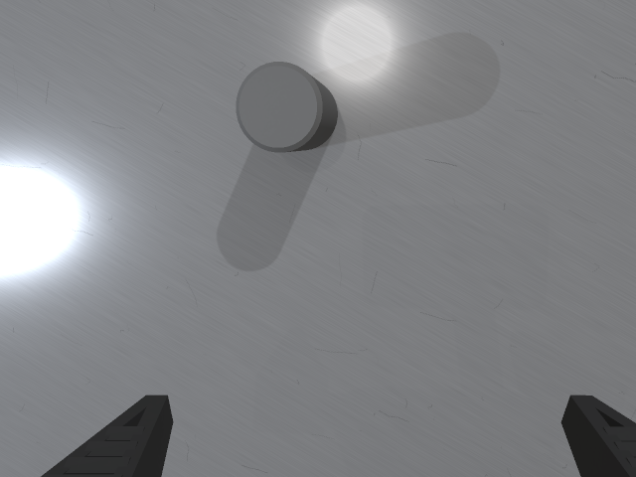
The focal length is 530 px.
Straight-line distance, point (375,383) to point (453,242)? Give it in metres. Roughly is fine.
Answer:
0.07 m
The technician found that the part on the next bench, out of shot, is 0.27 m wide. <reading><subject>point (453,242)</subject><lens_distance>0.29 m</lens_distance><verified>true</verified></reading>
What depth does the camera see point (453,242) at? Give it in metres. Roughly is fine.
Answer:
0.29 m
